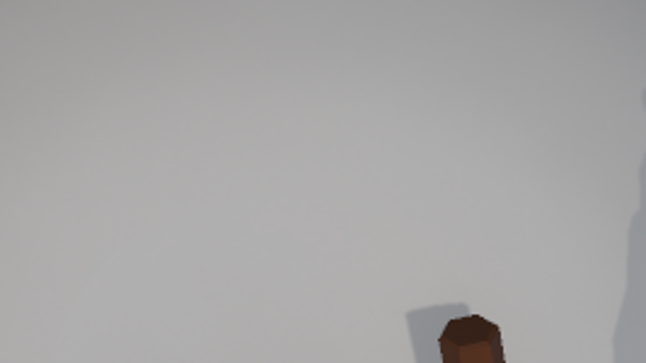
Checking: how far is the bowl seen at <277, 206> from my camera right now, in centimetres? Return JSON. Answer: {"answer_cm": 10.8}
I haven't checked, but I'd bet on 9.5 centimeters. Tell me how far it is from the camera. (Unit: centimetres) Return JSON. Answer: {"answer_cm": 10.8}
